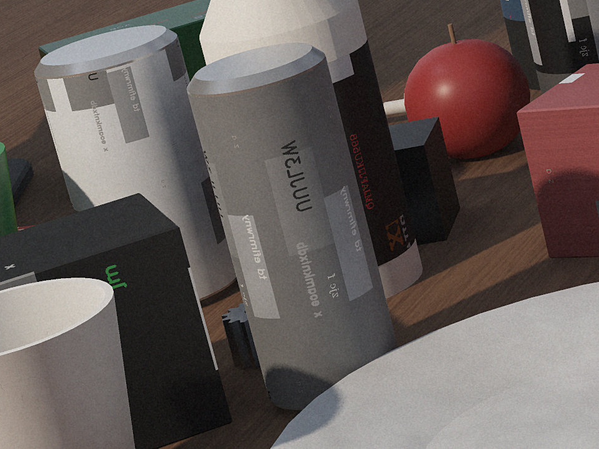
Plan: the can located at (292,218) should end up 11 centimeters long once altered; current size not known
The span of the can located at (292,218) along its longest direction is 12.9 centimeters.
